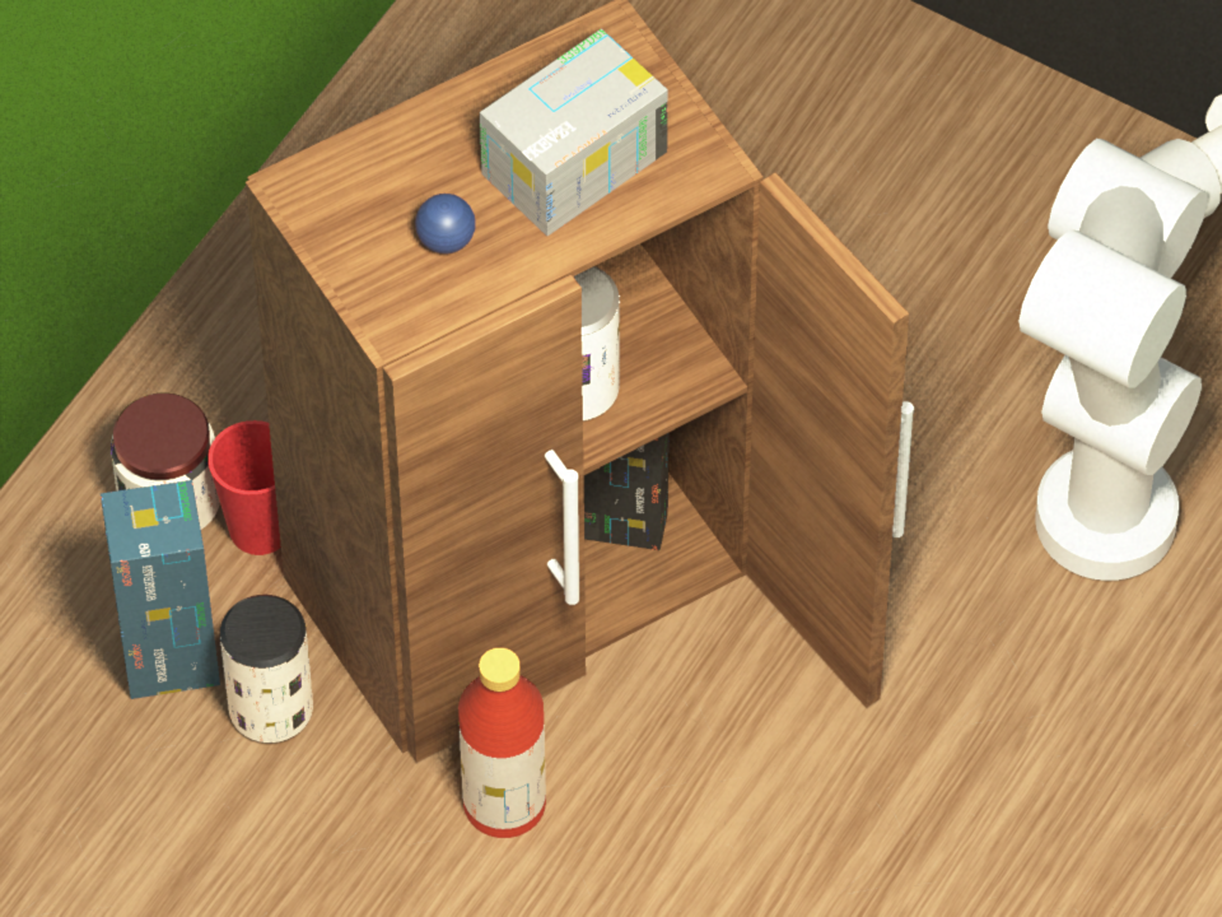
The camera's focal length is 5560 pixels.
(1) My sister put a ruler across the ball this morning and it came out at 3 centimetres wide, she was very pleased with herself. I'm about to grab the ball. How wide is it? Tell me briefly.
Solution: 3 centimetres wide.
